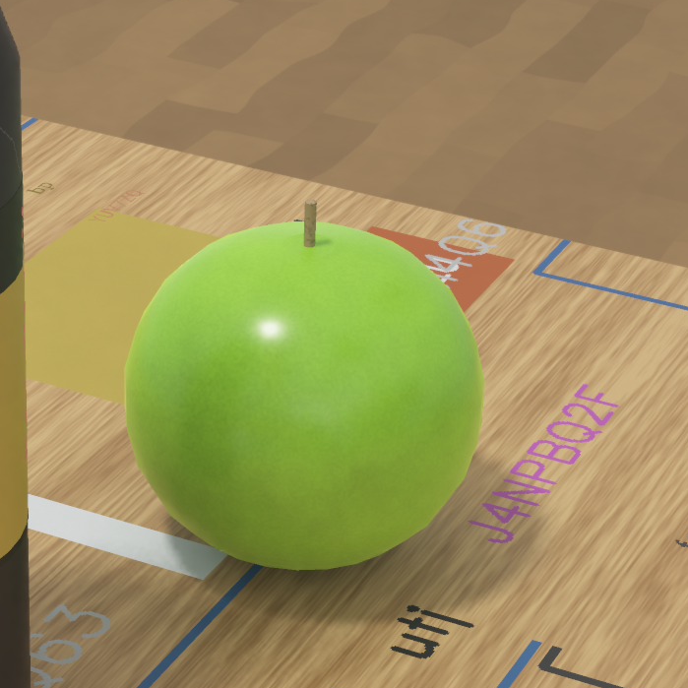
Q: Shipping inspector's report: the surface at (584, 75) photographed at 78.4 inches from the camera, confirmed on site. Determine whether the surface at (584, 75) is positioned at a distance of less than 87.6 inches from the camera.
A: Yep
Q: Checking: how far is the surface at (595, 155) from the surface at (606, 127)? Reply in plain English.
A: I get 1.9 inches.
